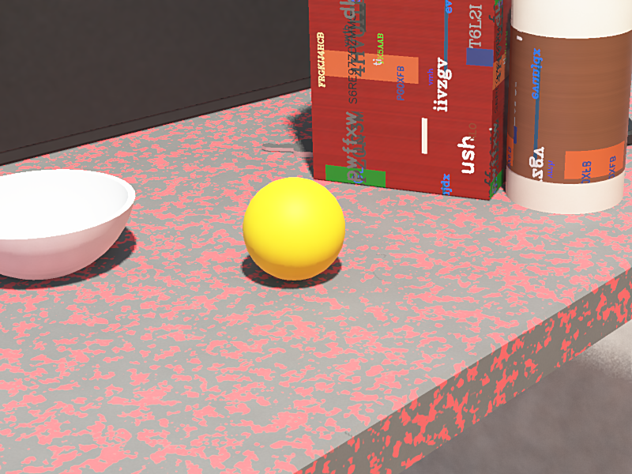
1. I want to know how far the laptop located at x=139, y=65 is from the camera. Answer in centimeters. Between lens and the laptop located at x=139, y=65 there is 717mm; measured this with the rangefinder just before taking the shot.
71.7 cm.
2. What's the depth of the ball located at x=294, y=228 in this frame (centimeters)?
51.6 cm.
